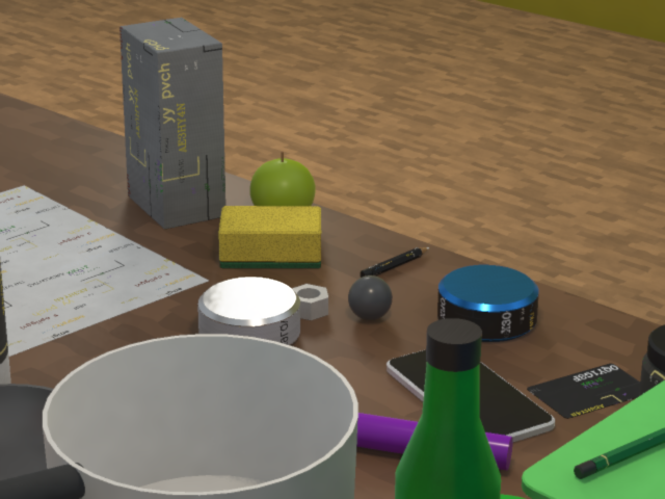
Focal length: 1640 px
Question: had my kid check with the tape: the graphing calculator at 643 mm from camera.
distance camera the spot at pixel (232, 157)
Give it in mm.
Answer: 3450 mm

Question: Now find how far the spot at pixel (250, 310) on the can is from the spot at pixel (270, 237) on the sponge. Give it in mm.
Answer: 152 mm

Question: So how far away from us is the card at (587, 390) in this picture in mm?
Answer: 1298 mm

